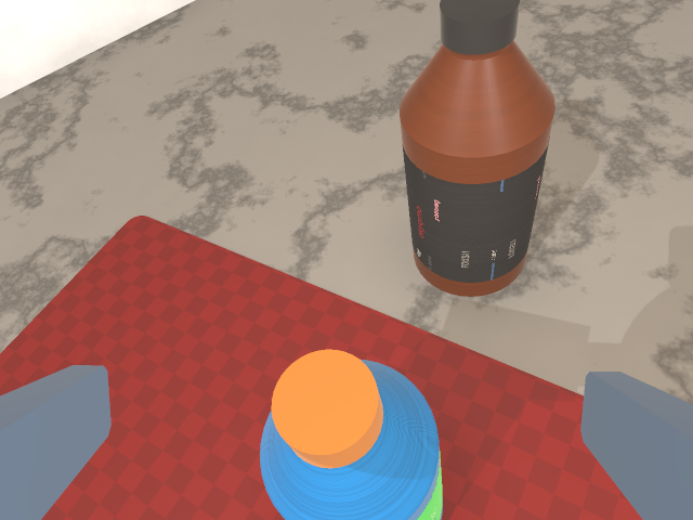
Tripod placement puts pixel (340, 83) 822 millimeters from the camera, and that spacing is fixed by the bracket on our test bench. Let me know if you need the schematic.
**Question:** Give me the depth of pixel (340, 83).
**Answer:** It's 822 millimeters.

